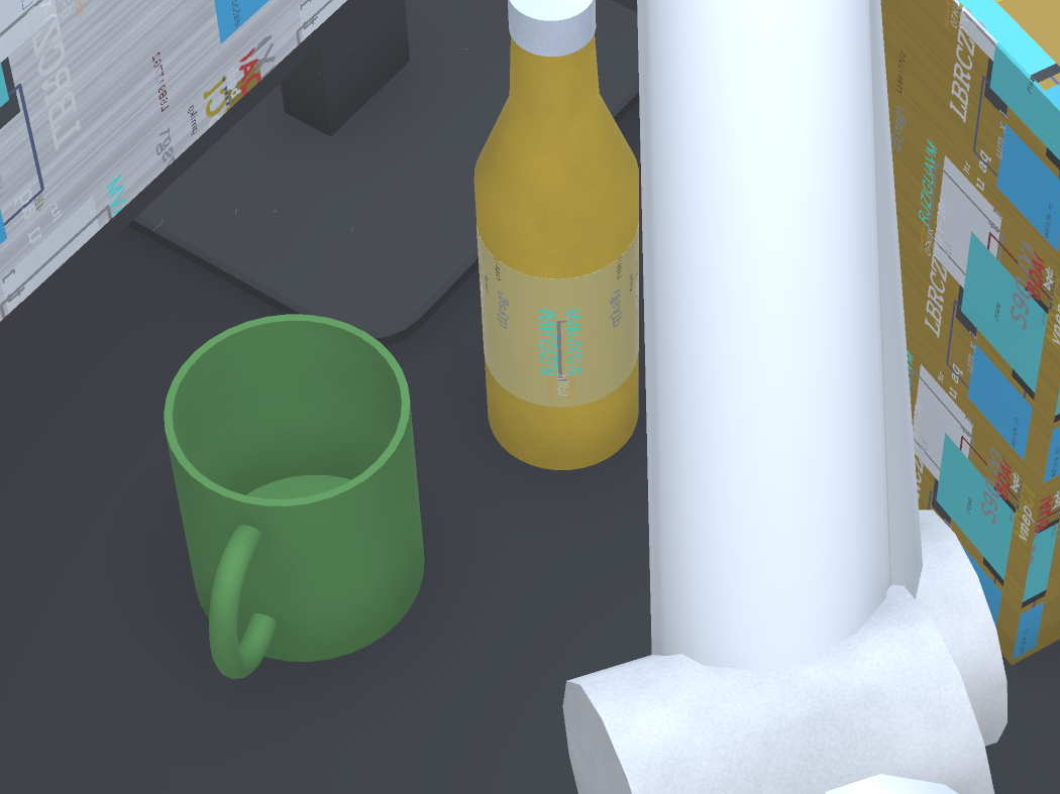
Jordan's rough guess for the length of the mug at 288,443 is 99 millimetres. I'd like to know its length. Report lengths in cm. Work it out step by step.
Distance from the camera: about 113.6 cm
Opposite edges: (268, 317), (334, 657)
Apparent size = sqrt((334 - 268)^2 + (657 - 317)^2) = 346 px
Focal length: about 3080 px
True size = distance from the camera * apparent size / focal length = 113.6 * 346 / 3080 = 12.8 cm
